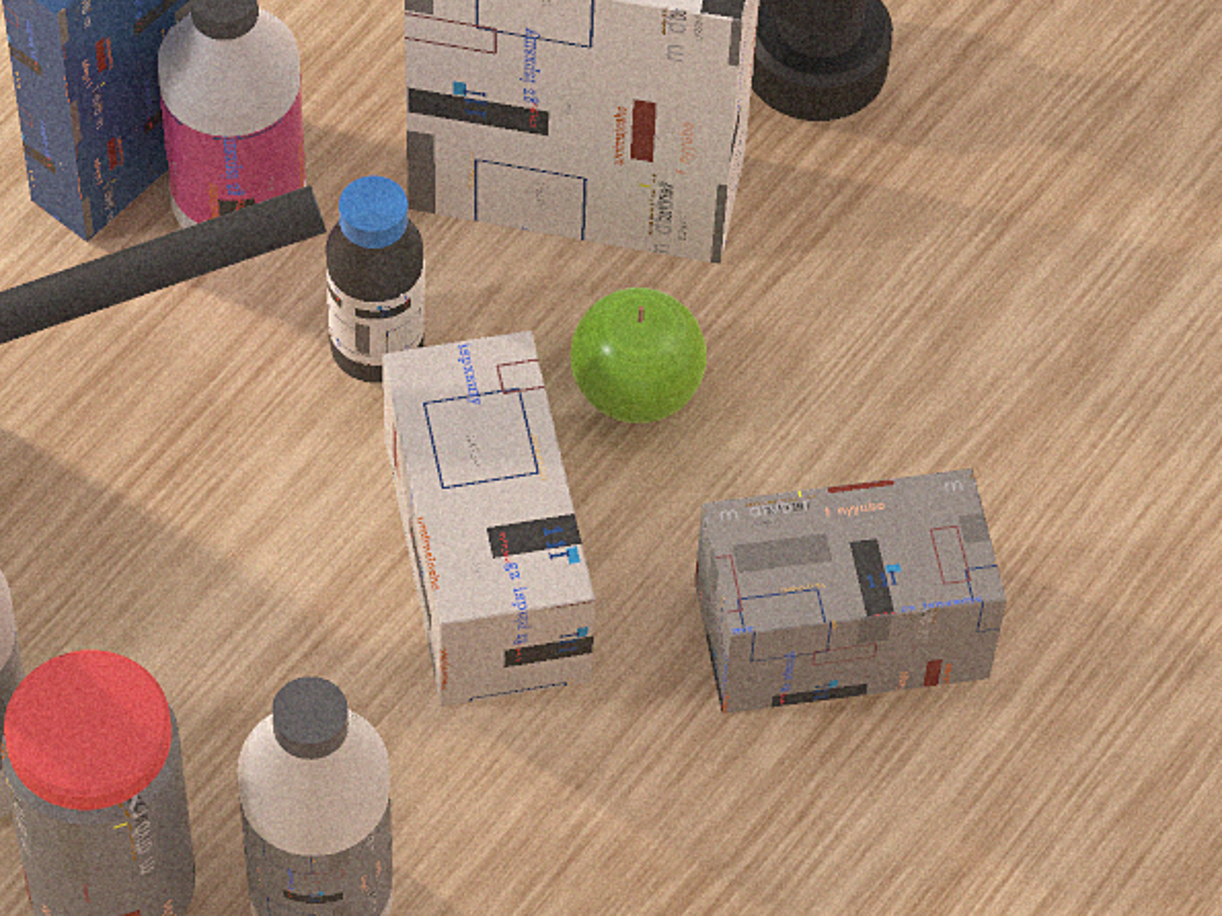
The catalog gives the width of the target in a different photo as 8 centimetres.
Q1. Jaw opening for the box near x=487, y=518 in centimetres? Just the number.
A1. 7

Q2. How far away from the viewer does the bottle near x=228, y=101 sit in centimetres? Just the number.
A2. 189

